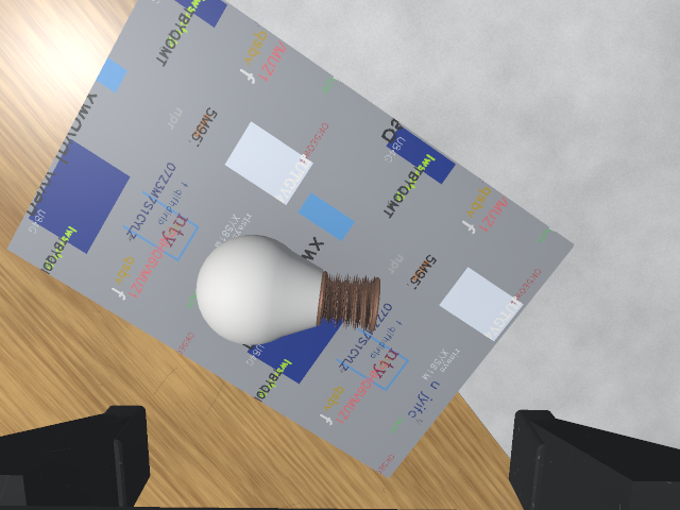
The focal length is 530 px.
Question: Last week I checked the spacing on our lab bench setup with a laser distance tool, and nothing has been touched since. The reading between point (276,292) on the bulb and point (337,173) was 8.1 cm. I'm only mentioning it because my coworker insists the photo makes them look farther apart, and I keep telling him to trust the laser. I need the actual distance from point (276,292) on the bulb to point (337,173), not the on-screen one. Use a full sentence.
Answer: A straight line from point (276,292) on the bulb to point (337,173) would be 8.1 cm long.

